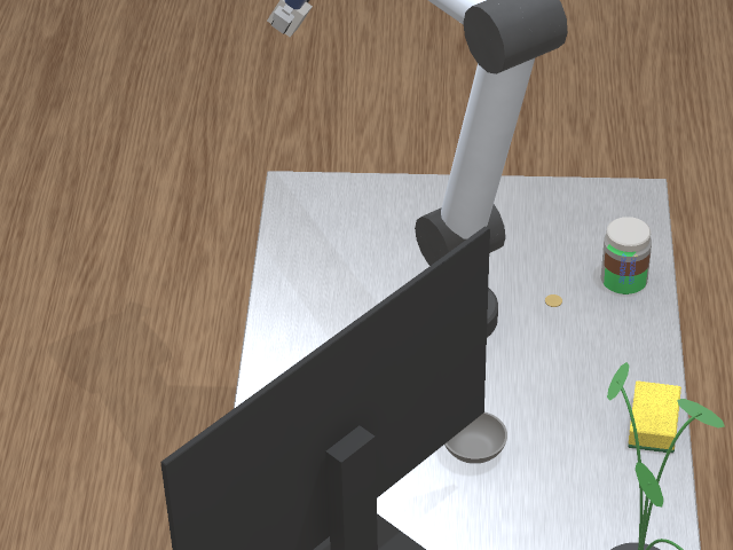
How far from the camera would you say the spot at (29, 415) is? 3.5 m.
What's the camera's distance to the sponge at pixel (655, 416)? 2.58 m.
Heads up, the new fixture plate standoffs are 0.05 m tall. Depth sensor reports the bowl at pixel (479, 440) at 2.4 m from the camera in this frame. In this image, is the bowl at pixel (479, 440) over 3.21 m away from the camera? No.
